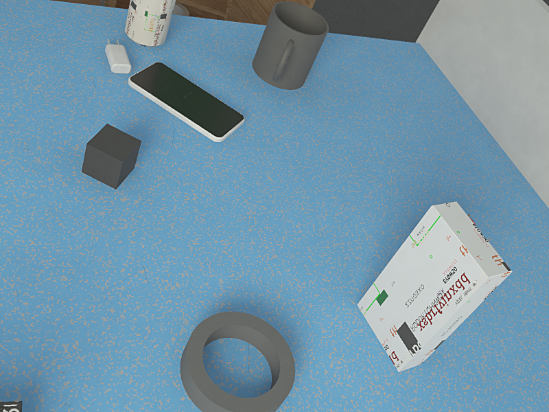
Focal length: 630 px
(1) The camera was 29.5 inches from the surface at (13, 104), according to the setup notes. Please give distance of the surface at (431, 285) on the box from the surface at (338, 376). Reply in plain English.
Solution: 5.3 inches
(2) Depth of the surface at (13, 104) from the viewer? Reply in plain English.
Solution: Based on your figure, 29.5 inches.
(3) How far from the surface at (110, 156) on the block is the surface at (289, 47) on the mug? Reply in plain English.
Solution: I get 13.3 inches.
